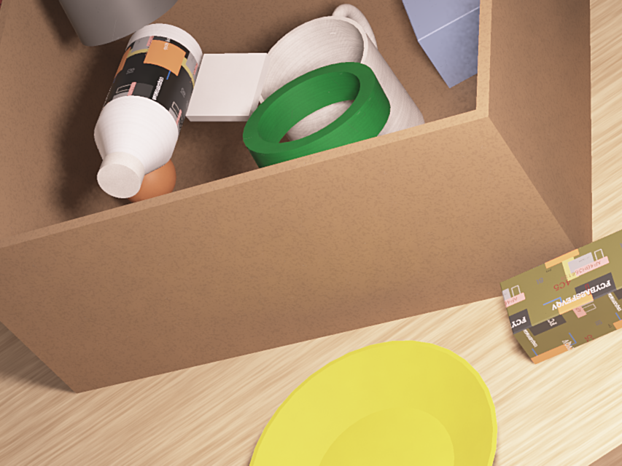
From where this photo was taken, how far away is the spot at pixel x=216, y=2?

5.1 feet

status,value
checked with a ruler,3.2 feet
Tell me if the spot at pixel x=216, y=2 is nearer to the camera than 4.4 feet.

Yep

